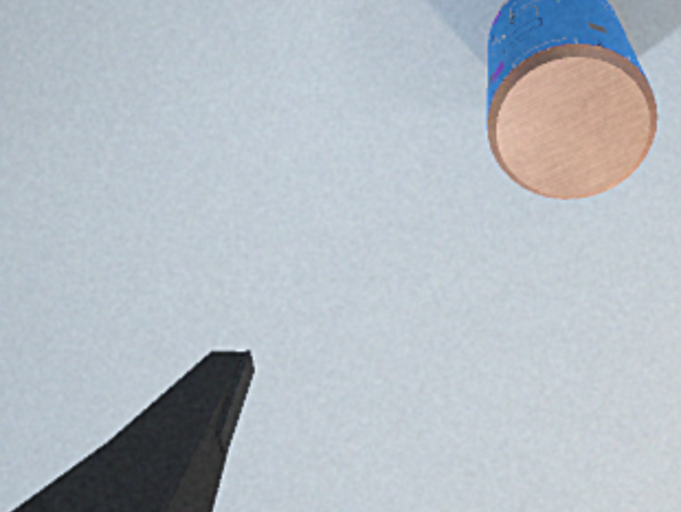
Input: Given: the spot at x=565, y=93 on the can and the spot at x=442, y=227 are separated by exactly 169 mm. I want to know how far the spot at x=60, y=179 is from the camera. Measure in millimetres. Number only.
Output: 454
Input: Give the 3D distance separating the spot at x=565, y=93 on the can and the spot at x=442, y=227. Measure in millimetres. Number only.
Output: 169
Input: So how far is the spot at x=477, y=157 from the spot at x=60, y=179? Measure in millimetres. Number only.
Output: 239
